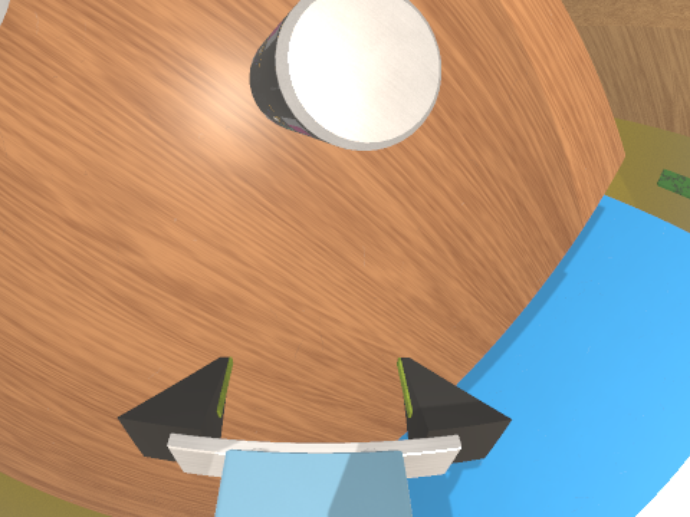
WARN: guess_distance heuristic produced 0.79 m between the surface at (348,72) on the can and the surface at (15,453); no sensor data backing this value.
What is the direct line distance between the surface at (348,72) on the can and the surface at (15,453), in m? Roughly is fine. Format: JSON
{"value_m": 0.51}
